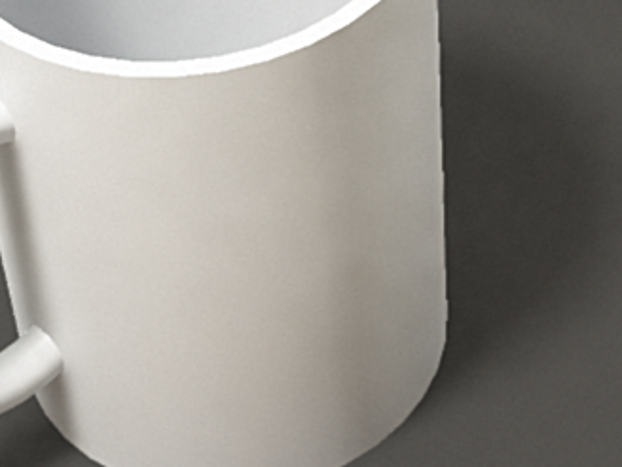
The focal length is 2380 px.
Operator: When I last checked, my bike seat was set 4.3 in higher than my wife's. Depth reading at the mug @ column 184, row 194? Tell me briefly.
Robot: Somewhere near 15.2 in.
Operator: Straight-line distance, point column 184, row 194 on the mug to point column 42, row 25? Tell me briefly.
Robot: About 2.9 in, straight-line.
